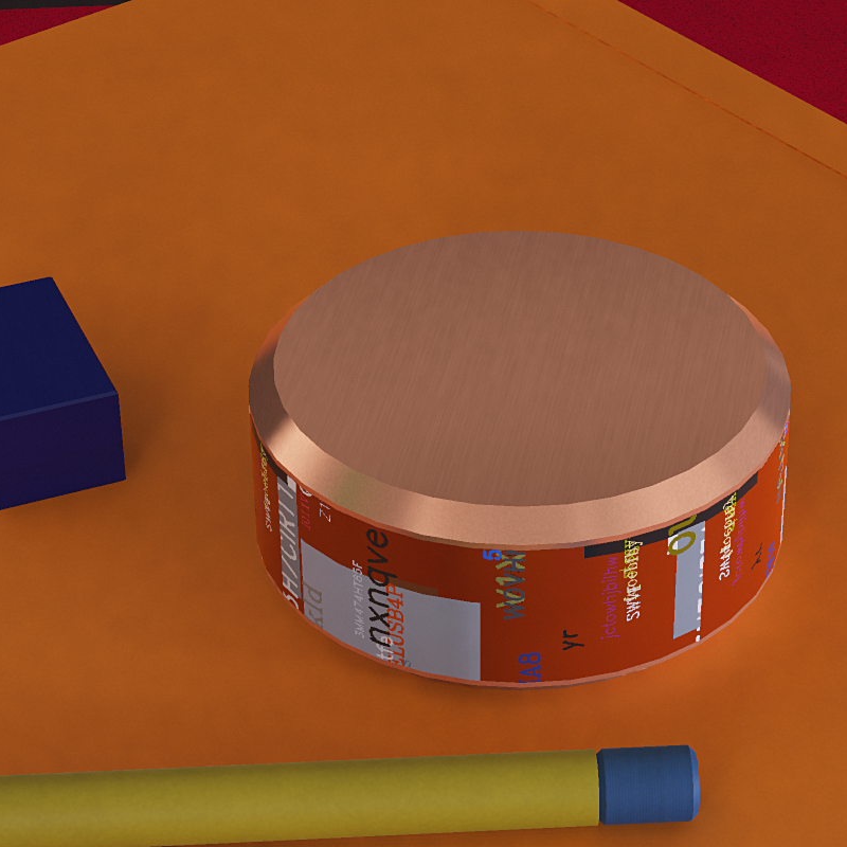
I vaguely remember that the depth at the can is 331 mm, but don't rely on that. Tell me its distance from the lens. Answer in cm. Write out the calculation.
Physical size ≈ 8.2 cm
Edge pixels: (252, 460), (786, 460)
Size in the image = 786 - 252 = 534 px
Focal length ≈ 3010 px
Distance = focal length * physical size / size in the image = 3010 * 8.2 / 534 = 46.2 cm
